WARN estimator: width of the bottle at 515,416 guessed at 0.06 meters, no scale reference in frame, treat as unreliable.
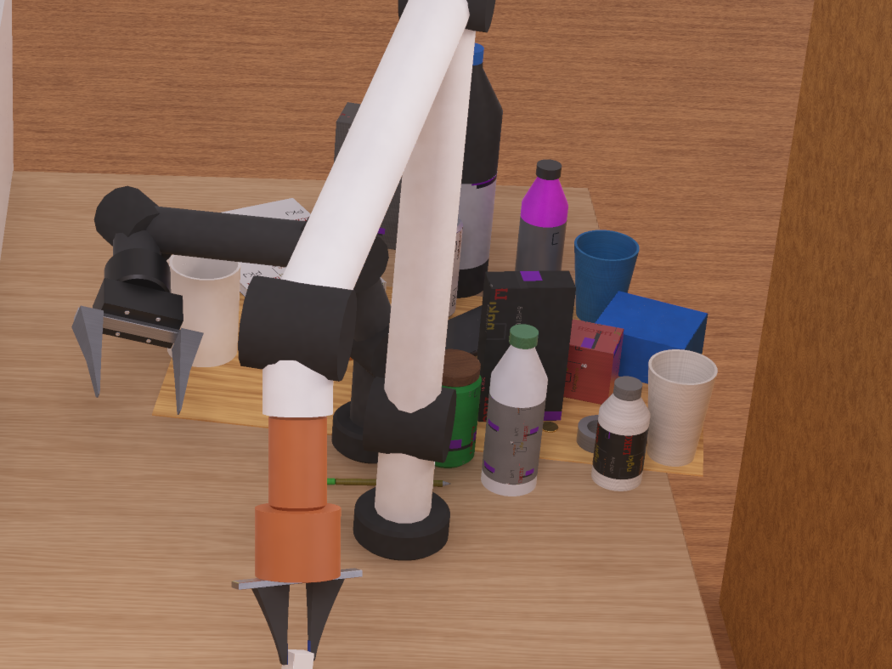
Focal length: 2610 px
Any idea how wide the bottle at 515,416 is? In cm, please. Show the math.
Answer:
Depth ~ 275.7 cm
Opposite edges: (487, 407), (544, 413)
Size in pixels = sqrt((544 - 487)**2 + (413 - 407)**2) = 57 px
Physical size = depth * size in pixels / focal length = 275.7 * 57 / 2610 = 6.0 cm
